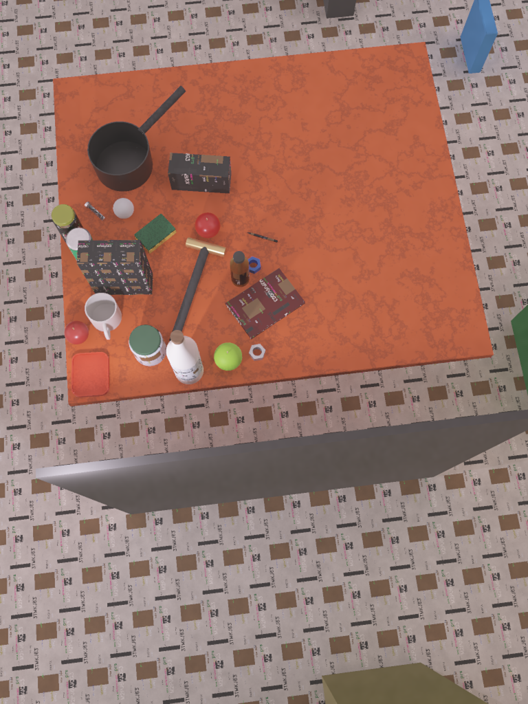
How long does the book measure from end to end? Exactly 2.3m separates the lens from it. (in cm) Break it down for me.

Depth ~ 230.0 cm, as given
Opposite edges: (238, 321), (292, 285)
Size in the image = sqrt((292 - 238)**2 + (321 - 285)**2) = 65 px
Focal length ~ 730 px
Physical size = depth * size in the image / focal length = 230.0 * 65 / 730 = 20.5 cm
